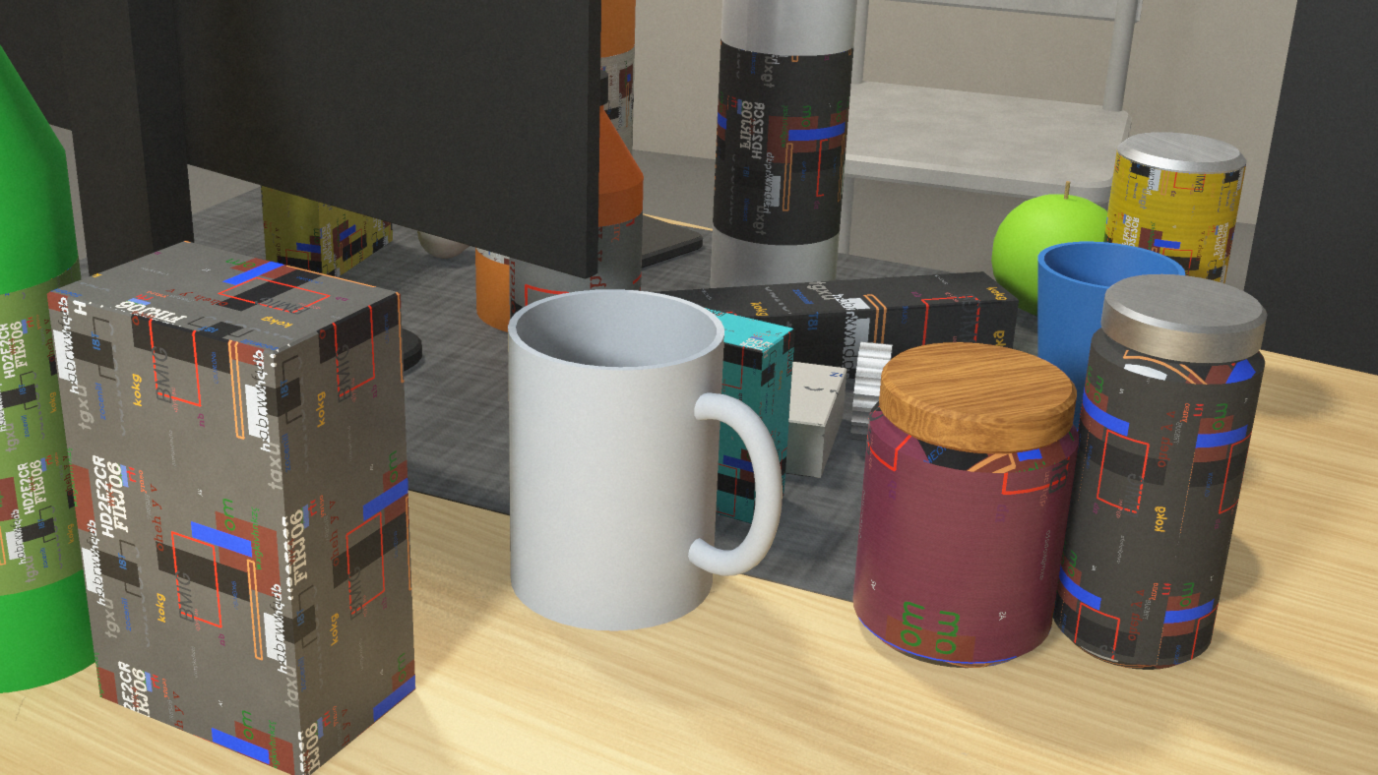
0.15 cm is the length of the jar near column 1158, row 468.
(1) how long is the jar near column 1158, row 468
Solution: I think there's been a mix-up: it looks like 0.149 meters, not 0.15 cm.
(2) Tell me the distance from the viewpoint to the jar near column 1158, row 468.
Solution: The camera is 0.586 meters from the jar near column 1158, row 468.
